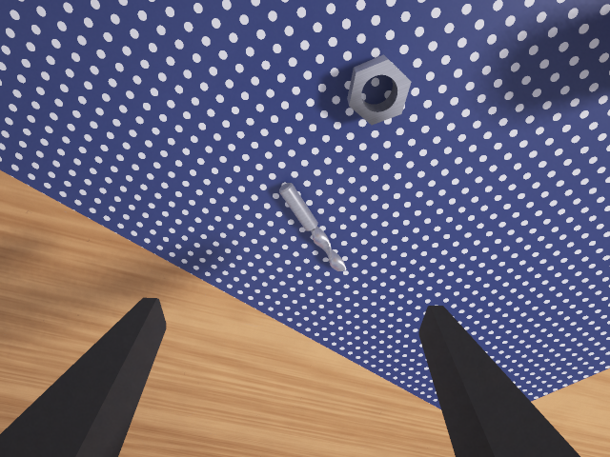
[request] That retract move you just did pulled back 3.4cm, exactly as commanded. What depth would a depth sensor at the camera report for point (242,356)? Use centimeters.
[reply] approximately 30.3cm
